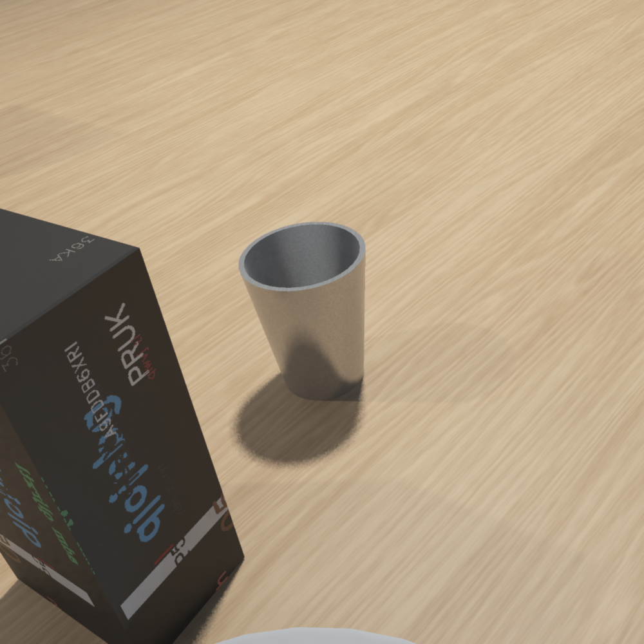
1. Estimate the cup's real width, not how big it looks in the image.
2.3 in
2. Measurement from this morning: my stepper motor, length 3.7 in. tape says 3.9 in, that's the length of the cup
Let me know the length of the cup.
3.9 in
